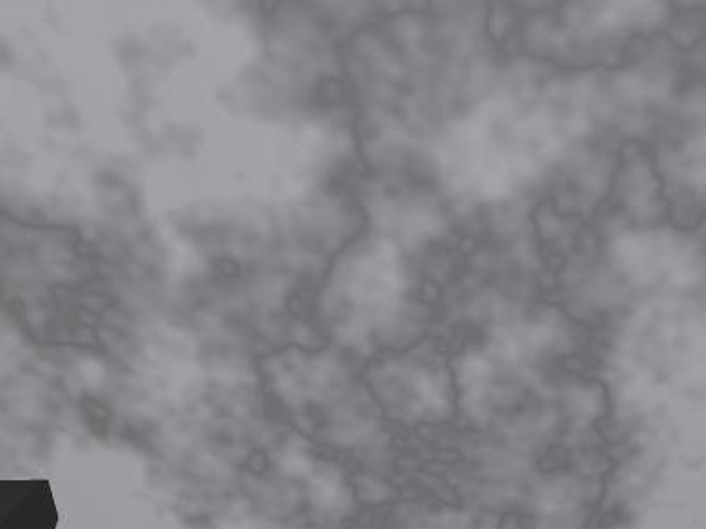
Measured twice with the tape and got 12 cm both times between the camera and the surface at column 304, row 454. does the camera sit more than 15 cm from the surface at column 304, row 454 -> no
